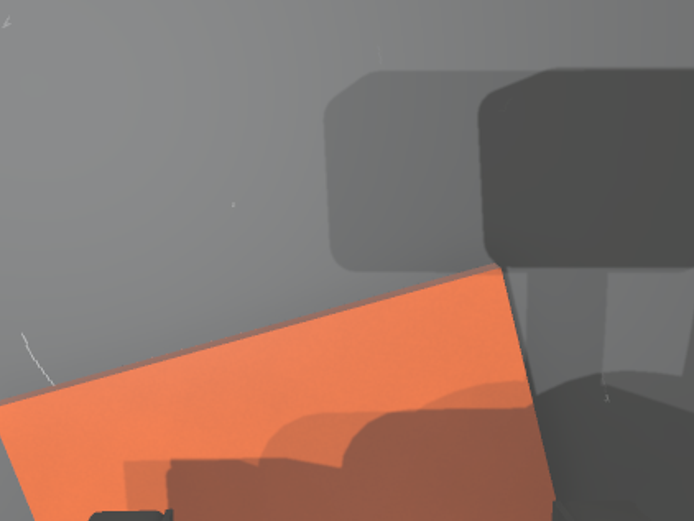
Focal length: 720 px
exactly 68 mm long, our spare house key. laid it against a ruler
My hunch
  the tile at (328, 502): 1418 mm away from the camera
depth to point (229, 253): 148 mm
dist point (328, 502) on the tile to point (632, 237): 83 mm
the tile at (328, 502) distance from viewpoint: 152 mm
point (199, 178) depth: 145 mm
